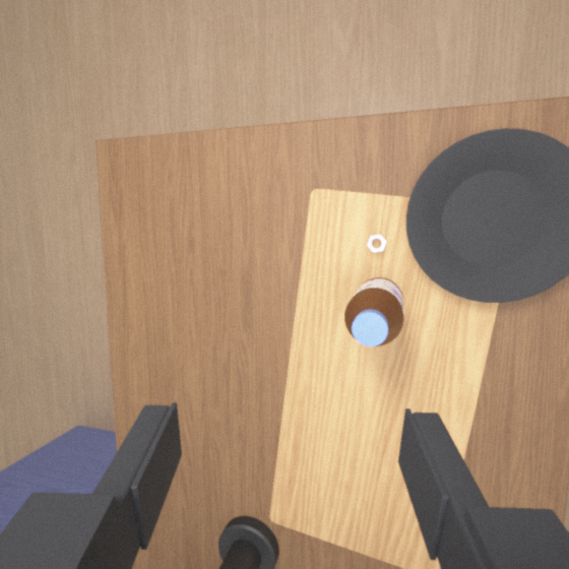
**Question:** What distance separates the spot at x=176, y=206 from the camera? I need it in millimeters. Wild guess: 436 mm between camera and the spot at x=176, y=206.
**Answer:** 534 mm

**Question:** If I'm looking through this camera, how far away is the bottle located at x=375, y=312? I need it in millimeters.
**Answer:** 326 mm

